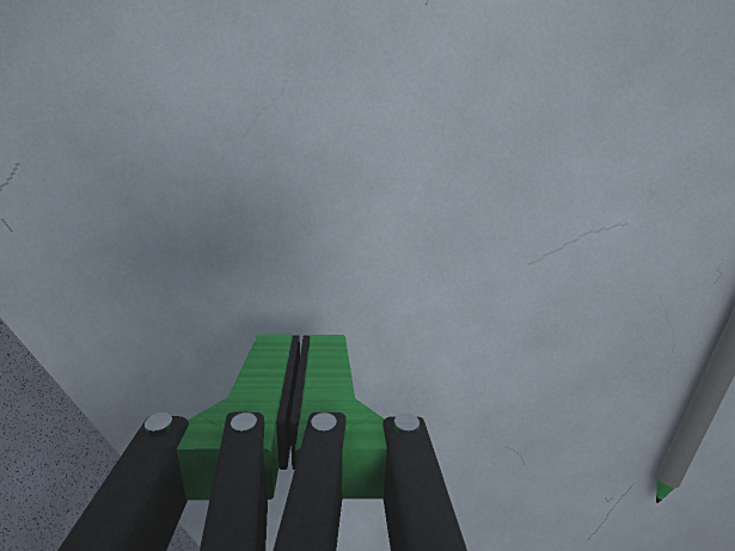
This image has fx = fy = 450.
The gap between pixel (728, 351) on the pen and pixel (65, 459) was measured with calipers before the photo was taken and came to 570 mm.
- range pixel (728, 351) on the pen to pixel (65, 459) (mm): 570
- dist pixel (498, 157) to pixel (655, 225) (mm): 54
